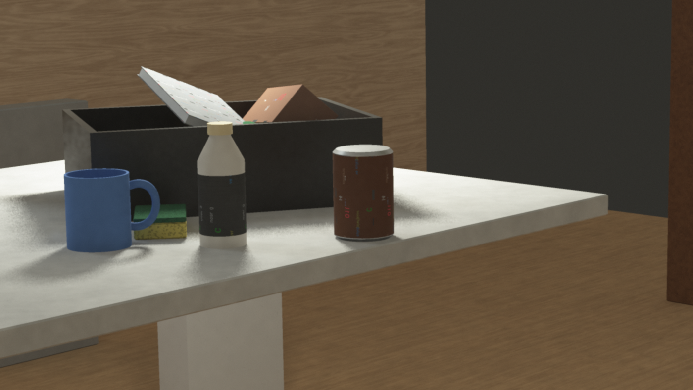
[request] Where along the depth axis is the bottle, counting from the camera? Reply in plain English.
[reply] I'd say 1.84 metres.
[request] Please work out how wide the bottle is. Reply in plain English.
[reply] It measures about 0.06 metres.
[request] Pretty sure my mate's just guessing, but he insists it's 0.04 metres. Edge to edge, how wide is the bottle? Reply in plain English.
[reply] The bottle: about 0.06 metres.
